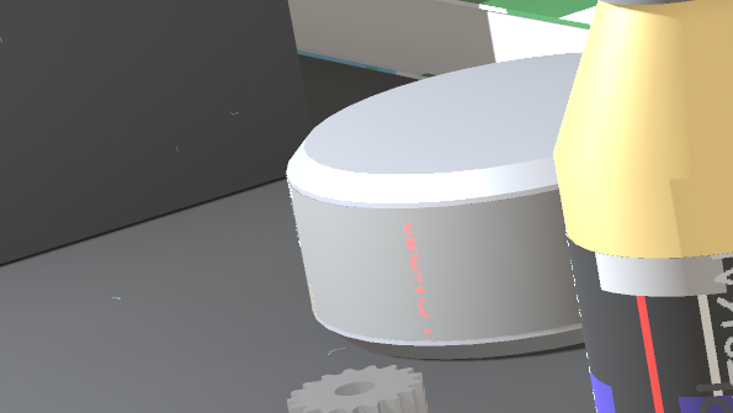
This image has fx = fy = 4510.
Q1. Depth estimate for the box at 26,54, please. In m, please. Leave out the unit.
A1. 0.923

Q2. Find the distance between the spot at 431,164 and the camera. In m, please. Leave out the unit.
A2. 0.809

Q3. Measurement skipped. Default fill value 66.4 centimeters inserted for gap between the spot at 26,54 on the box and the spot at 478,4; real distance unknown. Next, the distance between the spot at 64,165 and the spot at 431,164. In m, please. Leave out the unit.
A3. 0.142

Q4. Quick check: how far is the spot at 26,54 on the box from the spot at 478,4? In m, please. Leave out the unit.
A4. 0.115

